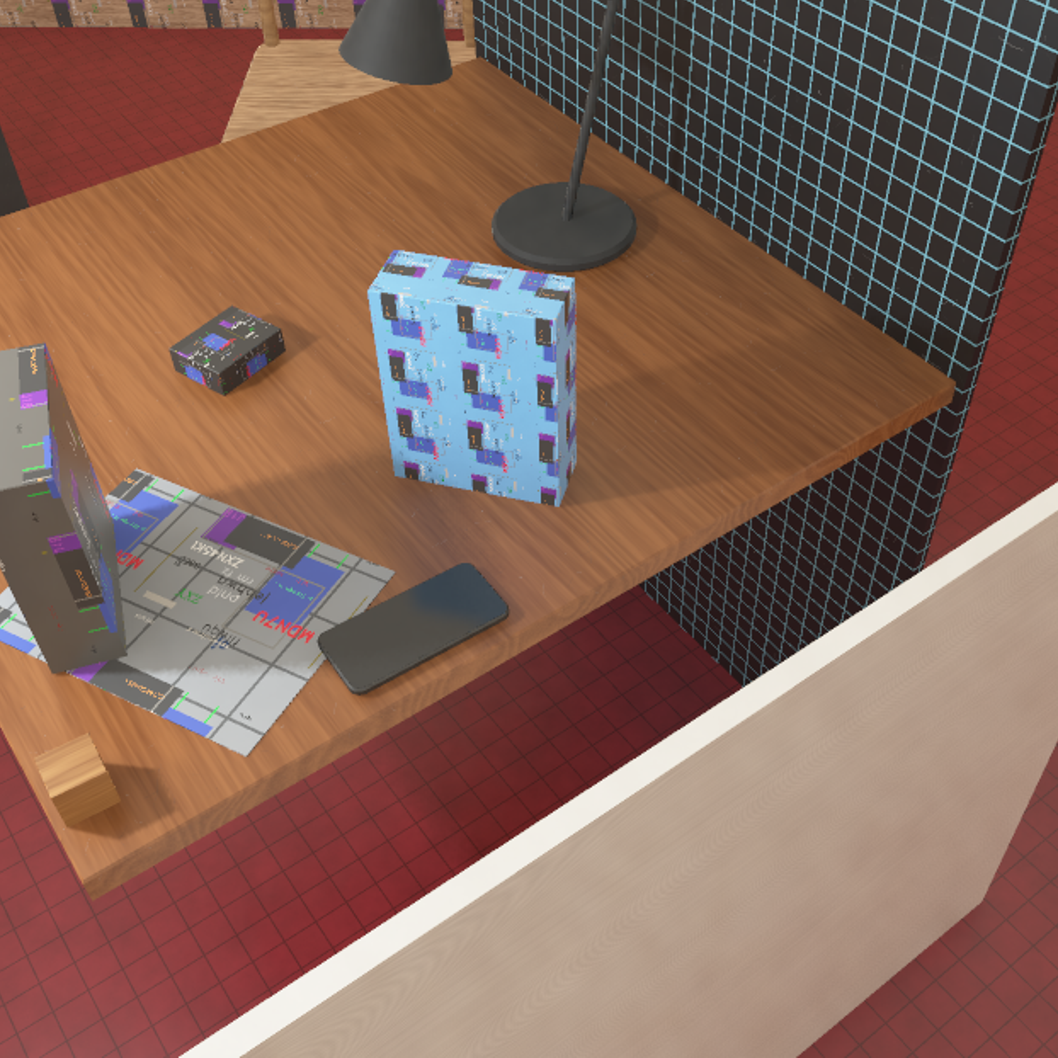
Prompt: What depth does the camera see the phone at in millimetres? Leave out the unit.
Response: 1057

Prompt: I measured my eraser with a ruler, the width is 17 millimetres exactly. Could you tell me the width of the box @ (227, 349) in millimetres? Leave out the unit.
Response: 95

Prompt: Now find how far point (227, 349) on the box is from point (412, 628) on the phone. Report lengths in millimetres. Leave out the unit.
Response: 402

